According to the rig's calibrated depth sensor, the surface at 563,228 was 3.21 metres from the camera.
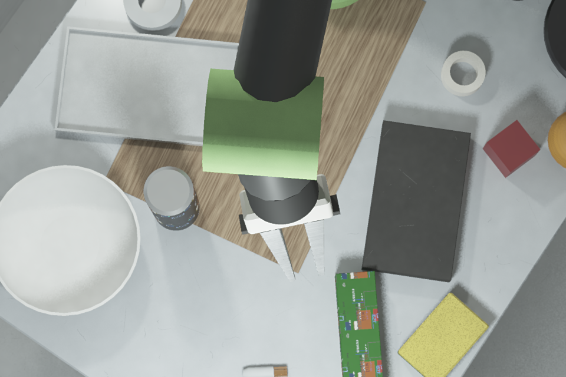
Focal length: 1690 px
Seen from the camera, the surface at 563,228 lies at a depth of 3.21 metres.
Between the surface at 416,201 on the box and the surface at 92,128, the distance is 0.47 metres.
